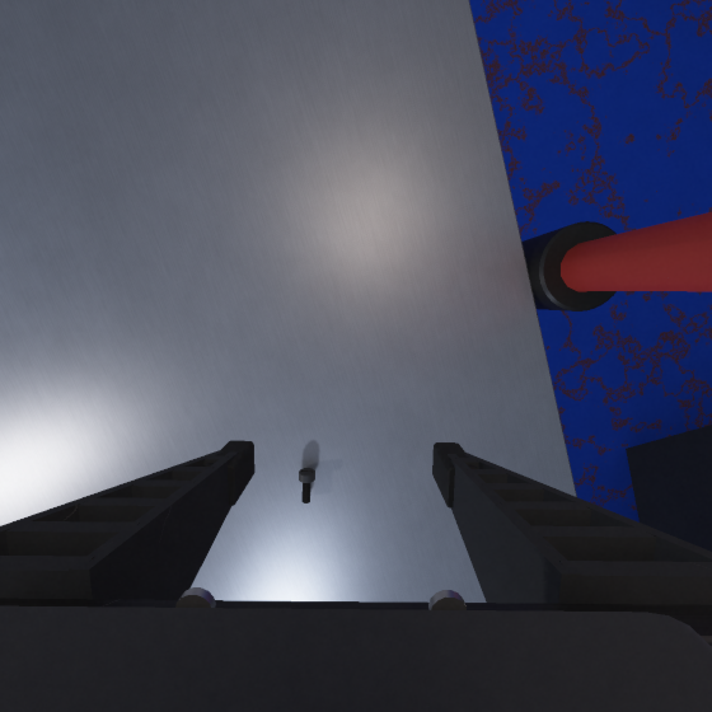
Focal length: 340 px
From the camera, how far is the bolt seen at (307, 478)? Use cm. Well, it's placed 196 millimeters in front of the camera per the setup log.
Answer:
19.6 cm
